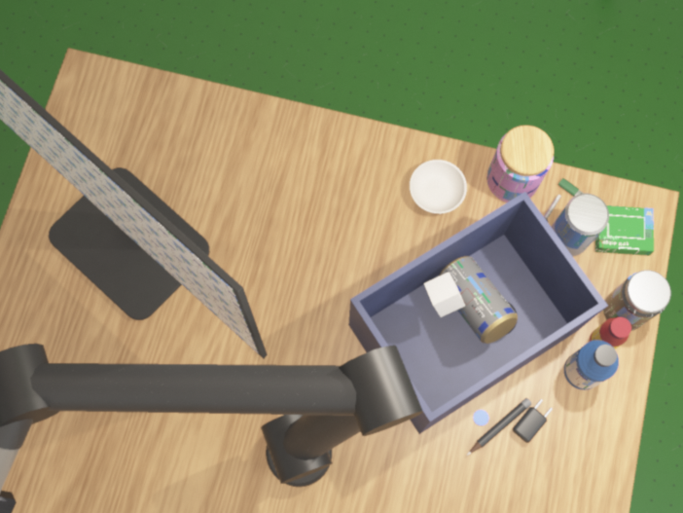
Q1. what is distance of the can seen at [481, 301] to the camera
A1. 1.39 m or so.

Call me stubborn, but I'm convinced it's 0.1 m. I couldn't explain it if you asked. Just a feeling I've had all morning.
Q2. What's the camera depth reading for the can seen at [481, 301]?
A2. Approximately 1.39 m.

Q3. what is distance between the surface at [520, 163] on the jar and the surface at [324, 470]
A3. It's about 0.54 m.

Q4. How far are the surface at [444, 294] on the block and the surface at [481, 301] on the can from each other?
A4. The distance is about 0.06 m.

